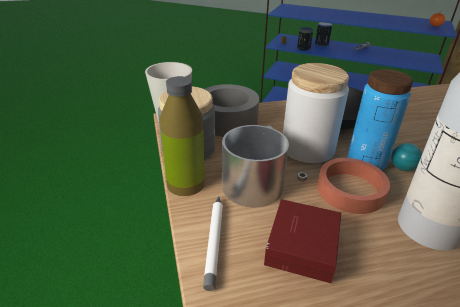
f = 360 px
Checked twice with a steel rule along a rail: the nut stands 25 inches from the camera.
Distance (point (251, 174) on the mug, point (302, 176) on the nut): 6 inches
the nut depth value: 25 inches
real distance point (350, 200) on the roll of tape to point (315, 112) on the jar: 6 inches
